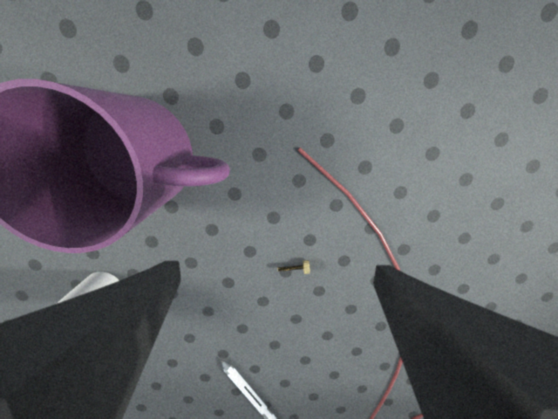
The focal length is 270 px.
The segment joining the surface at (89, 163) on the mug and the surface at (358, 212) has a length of 22.5 cm.
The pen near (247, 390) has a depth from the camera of 28.8 cm.
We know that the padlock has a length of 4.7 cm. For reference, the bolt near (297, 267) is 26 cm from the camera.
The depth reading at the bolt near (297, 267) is 26 cm.
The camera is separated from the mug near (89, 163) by 22.8 cm.
